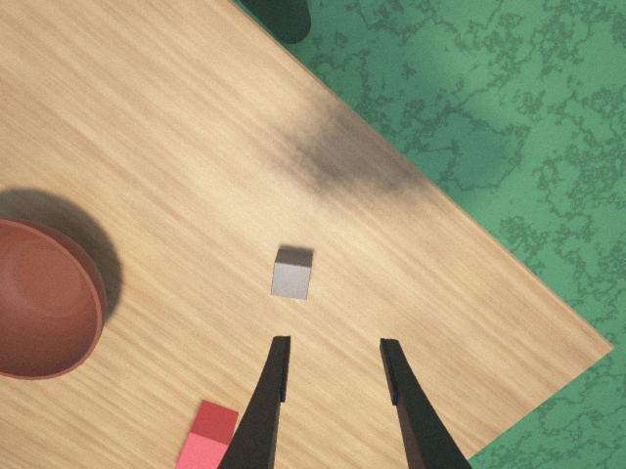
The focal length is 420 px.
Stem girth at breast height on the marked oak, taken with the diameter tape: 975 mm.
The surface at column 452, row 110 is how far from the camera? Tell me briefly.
About 1006 mm.

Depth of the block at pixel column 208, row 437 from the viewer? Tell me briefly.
I'd estimate 338 mm.

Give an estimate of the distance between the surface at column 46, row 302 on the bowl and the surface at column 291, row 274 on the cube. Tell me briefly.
205 mm

